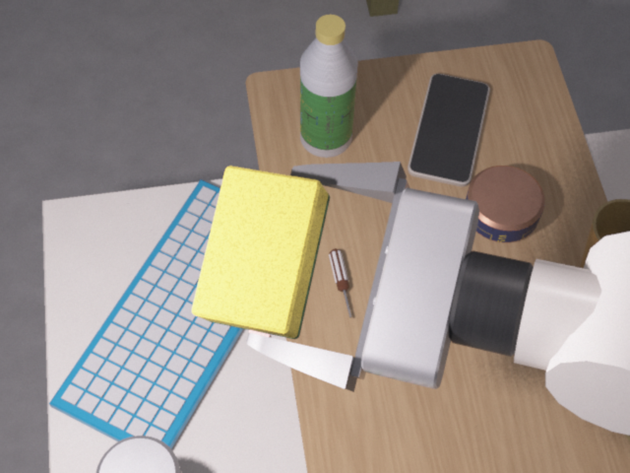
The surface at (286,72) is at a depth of 1247 mm.
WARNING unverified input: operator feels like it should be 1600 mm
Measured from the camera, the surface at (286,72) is 1247 mm away.
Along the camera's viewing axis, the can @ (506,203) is 1116 mm out.
